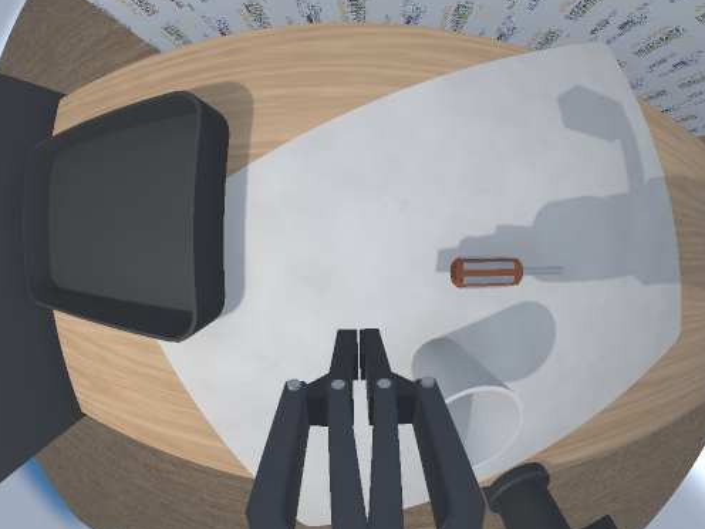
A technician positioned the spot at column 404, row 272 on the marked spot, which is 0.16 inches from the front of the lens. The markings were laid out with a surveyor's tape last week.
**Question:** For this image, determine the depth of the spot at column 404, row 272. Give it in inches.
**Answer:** I think there's been a mix-up: it looks like 9.1 inches, not 0.16 inches.

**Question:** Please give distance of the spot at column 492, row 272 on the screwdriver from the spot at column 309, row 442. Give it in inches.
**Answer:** 9.6 inches.

